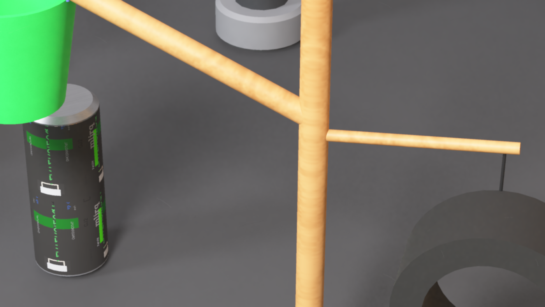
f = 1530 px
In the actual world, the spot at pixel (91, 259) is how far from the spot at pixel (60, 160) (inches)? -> 4
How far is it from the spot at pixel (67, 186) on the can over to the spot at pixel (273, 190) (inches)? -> 8
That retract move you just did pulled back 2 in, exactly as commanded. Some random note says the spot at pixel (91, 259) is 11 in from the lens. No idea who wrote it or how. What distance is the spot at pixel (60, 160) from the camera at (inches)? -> 41
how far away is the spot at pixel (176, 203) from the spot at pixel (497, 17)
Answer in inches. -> 17
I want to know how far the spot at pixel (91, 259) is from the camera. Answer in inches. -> 43
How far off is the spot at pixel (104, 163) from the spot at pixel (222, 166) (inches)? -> 4
